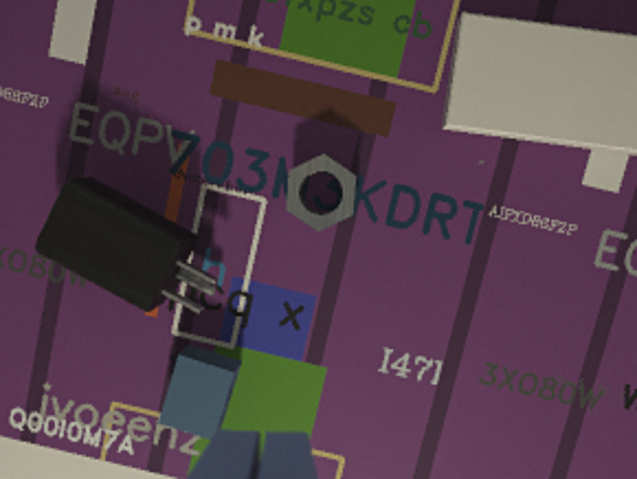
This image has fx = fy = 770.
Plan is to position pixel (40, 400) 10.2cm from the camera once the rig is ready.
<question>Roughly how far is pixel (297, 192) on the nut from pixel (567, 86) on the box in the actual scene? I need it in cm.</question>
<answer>10.6cm</answer>
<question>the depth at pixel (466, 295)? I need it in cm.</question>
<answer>30.9cm</answer>
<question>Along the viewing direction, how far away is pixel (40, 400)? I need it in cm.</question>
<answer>32.6cm</answer>
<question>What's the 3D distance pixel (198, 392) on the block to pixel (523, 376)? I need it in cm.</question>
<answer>13.2cm</answer>
